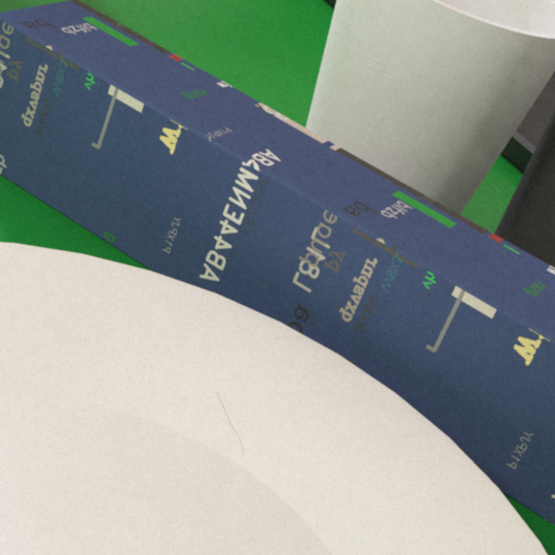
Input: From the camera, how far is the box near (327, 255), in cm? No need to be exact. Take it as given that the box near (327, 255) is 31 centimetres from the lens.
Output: 31 centimetres
